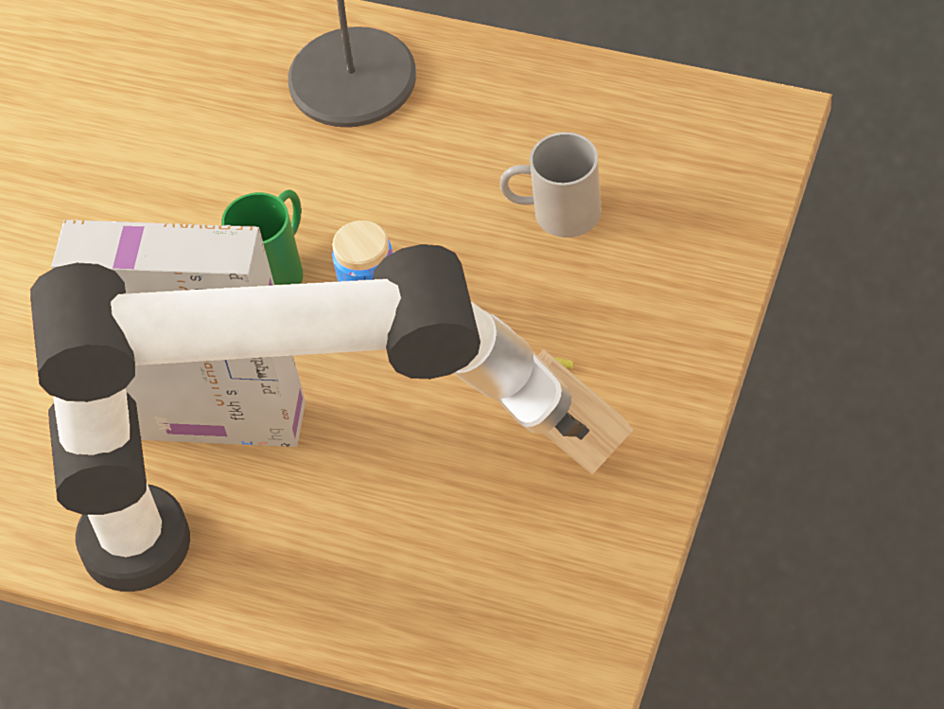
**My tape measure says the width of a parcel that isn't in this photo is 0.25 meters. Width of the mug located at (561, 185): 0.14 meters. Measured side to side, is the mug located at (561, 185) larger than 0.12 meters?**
Yes.

